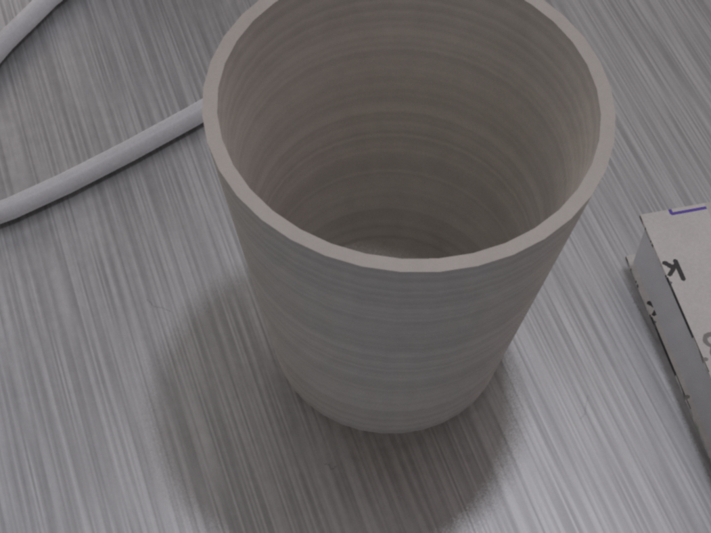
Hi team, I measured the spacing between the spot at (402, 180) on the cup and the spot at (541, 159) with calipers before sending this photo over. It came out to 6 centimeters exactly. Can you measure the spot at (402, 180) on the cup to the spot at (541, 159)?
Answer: 6 centimeters
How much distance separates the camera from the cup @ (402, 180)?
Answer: 44 centimeters
